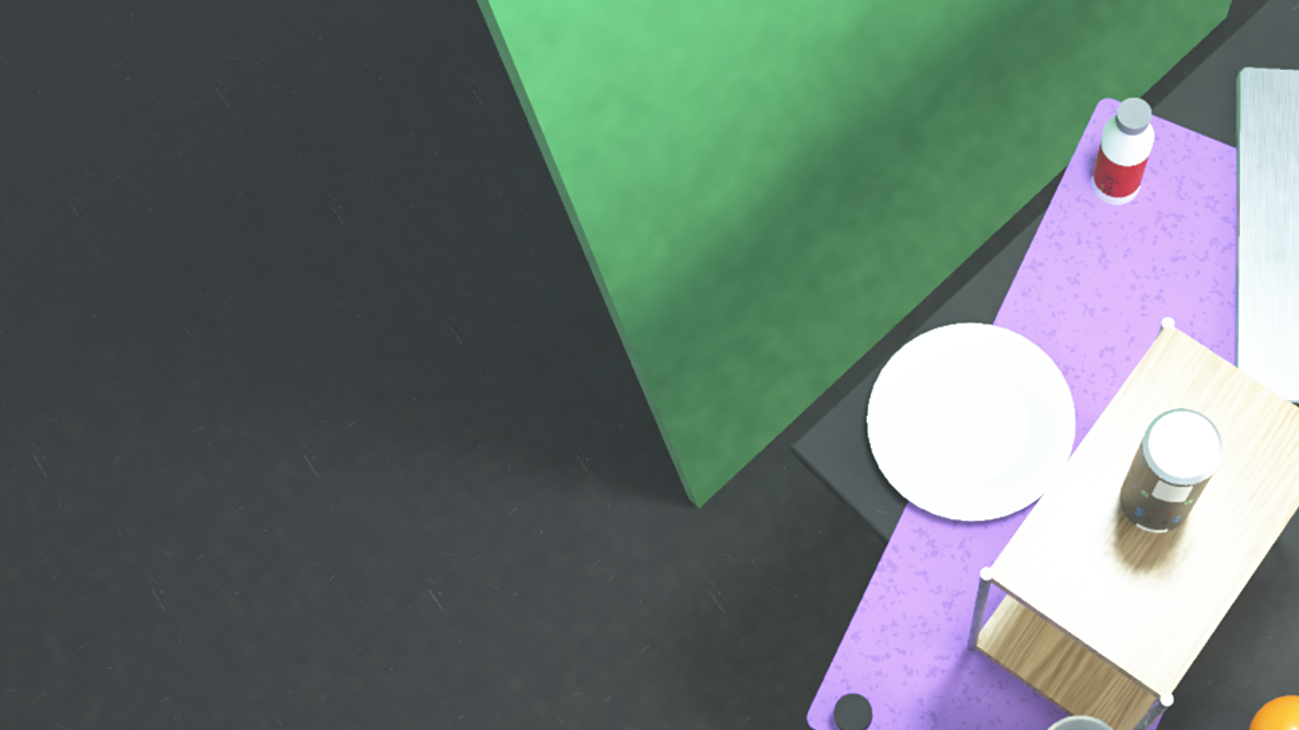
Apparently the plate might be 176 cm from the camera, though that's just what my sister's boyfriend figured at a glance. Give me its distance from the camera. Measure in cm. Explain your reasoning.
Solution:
Actual size ≈ 18.4 cm
Endpoints: (868, 422), (1074, 422)
Apparent size = 1074 − 868 = 206 px
Focal length ≈ 1770 px
Depth = focal length × actual size / apparent size = 1770 × 18.4 / 206 = 158.1 cm
